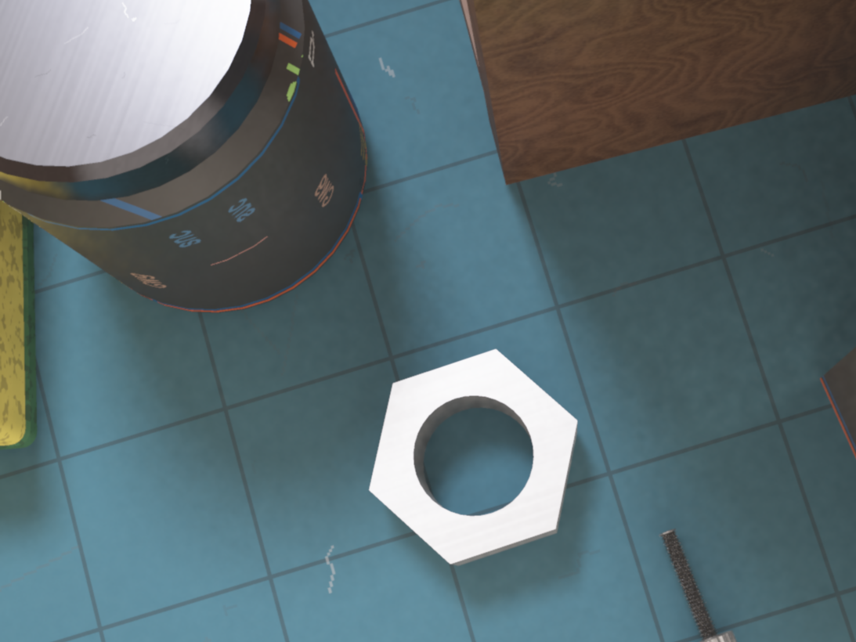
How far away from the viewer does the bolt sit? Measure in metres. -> about 0.305 m
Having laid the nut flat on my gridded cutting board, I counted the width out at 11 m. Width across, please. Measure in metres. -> About 0.039 m, going by the photo. Is 11 m a typo?
